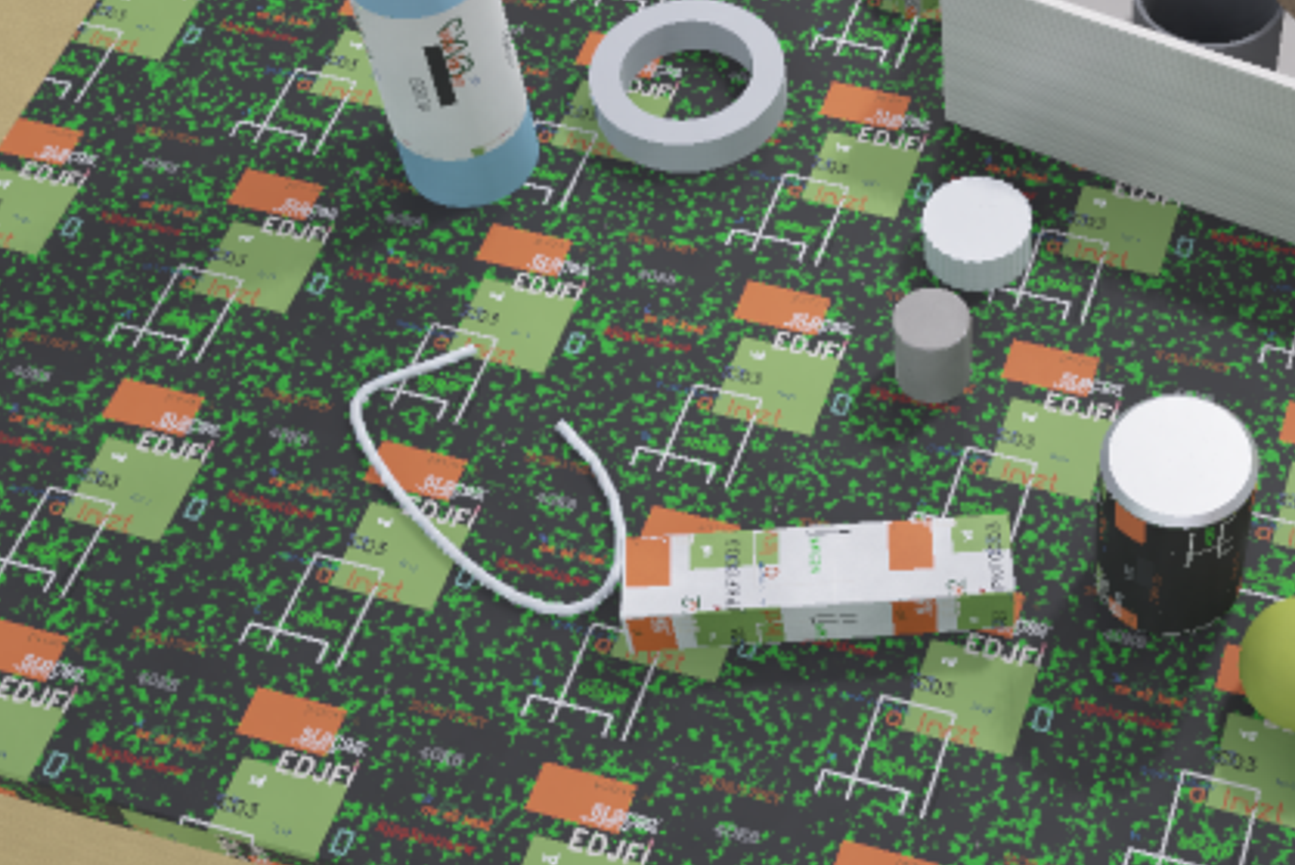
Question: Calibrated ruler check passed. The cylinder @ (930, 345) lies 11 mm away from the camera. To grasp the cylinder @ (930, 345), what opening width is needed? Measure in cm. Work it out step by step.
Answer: 11 mm can't be right, so I'll go by the picture.
Depth ≈ 121.6 cm
Edge pixels: (893, 345), (971, 345)
Apparent size = 971 - 893 = 78 px
Focal length ≈ 2380 px
Physical size = depth · apparent size / focal length = 121.6 · 78 / 2380 = 4.0 cm
